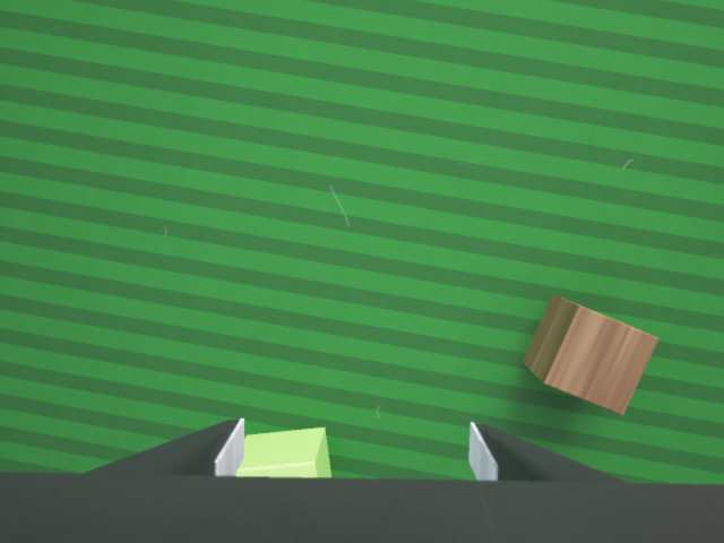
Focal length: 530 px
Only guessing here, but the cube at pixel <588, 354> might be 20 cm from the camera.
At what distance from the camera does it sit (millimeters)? Approx. 252 millimetres.
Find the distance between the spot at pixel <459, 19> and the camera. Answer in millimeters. Approx. 279 millimetres.
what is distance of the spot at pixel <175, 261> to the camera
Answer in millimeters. Approx. 298 millimetres.
